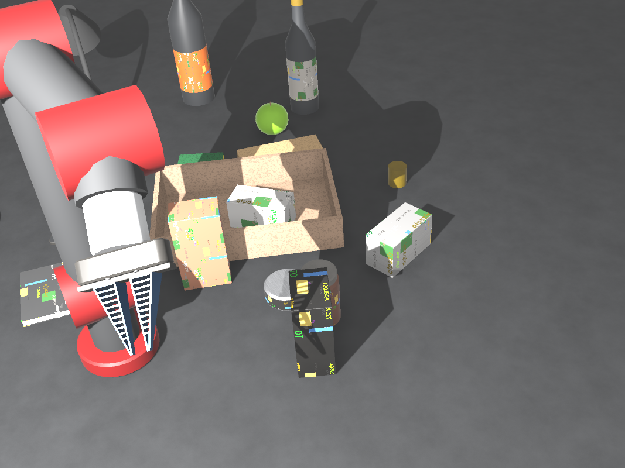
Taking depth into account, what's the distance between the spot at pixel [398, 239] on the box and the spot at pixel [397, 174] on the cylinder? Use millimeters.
272mm
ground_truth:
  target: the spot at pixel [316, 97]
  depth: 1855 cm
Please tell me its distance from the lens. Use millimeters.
About 1855mm, going by the photo. Is 1855 cm a typo?
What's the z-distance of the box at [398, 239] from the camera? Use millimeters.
1341mm
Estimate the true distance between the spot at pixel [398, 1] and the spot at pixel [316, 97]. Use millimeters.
764mm
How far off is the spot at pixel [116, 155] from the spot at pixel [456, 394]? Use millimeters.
676mm
